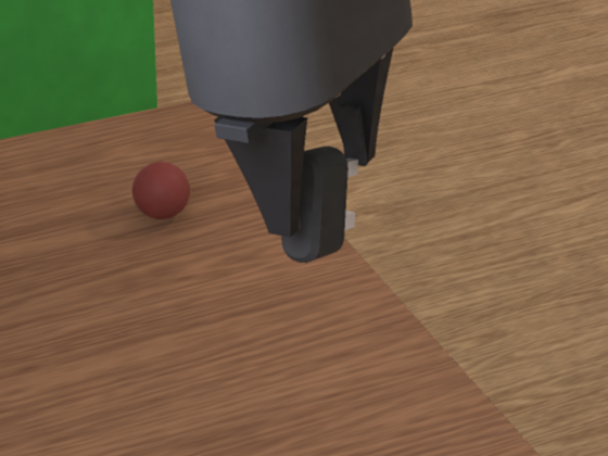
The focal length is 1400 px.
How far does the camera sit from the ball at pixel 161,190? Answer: Approximately 109.7 cm
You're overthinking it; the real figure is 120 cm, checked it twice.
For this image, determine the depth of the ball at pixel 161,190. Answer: 120 cm
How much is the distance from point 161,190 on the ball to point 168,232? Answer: Approximately 4 cm
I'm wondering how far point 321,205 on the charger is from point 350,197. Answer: Approximately 265 cm
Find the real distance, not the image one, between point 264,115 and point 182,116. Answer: Approximately 87.5 cm
